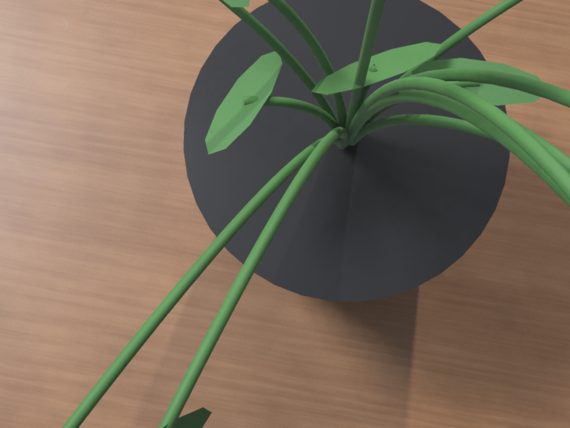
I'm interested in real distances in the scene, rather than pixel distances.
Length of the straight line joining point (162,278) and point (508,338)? 19.7 cm
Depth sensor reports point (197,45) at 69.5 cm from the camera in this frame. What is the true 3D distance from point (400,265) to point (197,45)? 22.3 cm
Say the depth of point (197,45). 69.5 cm
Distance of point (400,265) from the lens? 53.8 cm
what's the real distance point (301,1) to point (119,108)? 17.1 cm
